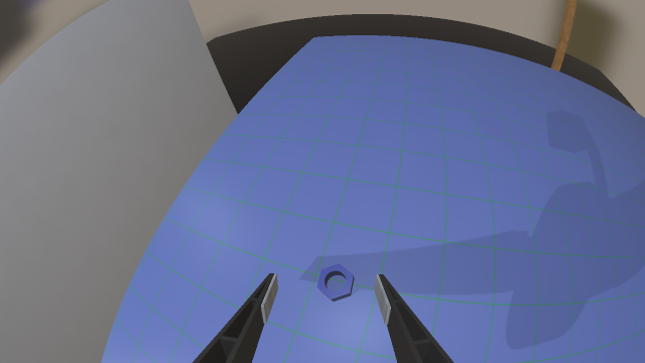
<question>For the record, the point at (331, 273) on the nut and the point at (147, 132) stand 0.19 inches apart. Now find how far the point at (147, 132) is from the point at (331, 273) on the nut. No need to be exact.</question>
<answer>0.19 inches can't be right. It looks like about 21 inches.</answer>
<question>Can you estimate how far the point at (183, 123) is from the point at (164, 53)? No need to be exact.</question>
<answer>About 8 inches.</answer>
